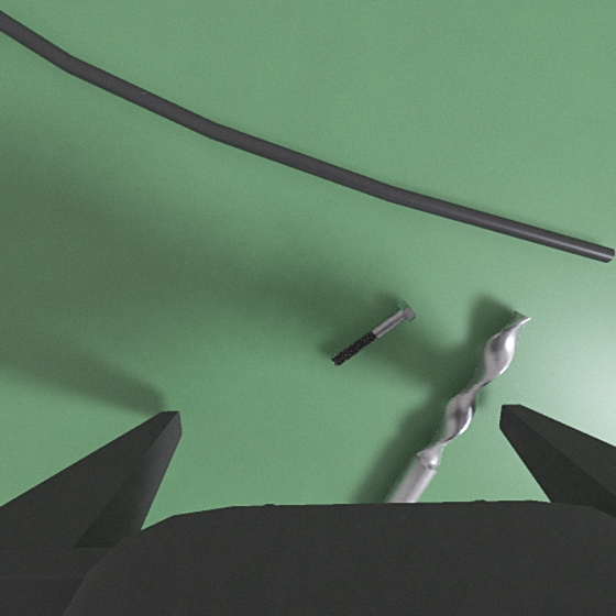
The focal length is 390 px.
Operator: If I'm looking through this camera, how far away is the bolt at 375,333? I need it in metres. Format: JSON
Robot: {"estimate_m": 0.126}
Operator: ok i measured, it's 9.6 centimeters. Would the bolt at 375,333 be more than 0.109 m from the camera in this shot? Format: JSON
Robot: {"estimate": false}
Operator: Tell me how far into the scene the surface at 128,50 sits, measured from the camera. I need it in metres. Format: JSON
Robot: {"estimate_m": 0.084}
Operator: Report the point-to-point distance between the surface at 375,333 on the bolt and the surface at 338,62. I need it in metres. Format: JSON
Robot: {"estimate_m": 0.061}
